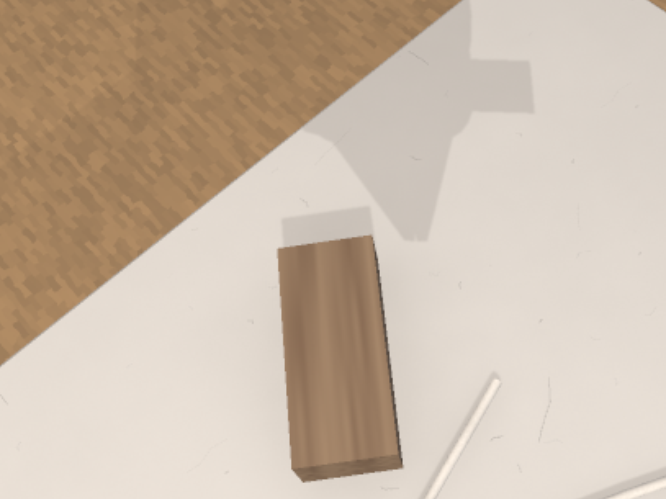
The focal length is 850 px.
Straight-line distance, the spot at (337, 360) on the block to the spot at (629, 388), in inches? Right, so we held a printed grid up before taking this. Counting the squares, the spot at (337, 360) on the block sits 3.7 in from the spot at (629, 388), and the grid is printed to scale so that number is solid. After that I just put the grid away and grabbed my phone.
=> 3.7 in.
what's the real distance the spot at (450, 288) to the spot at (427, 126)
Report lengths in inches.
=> Approximately 2.7 in.
